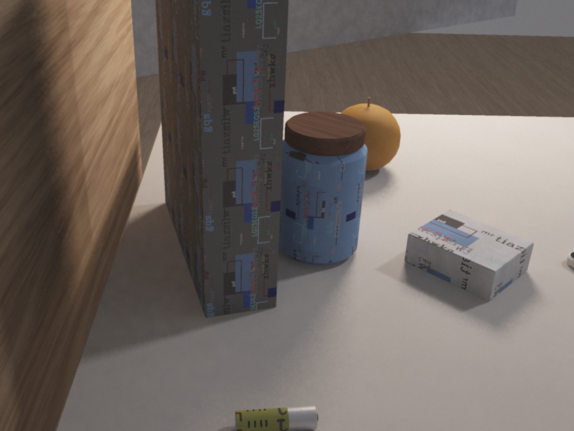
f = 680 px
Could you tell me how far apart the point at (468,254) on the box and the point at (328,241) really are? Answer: 11.6 cm.
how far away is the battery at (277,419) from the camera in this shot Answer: 41.2 cm.
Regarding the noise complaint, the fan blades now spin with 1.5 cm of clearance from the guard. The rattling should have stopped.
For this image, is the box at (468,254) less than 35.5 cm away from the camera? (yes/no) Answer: No.
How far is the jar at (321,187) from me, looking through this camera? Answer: 54.9 cm.
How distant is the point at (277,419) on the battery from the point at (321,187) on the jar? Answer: 20.4 cm.
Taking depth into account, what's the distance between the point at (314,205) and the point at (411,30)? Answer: 480.5 cm.
